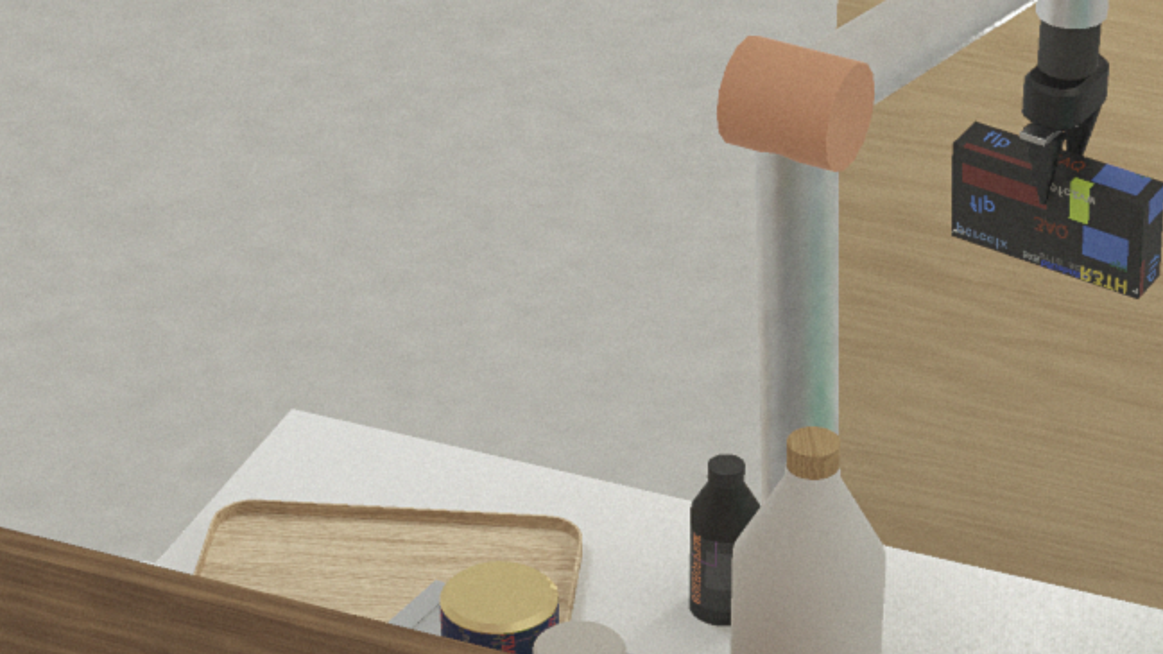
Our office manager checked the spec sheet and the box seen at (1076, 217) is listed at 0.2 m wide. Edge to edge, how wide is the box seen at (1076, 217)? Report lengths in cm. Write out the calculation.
True size = 20.0 cm (from the question)
No estimate is needed, so the answer is 20.0 cm.
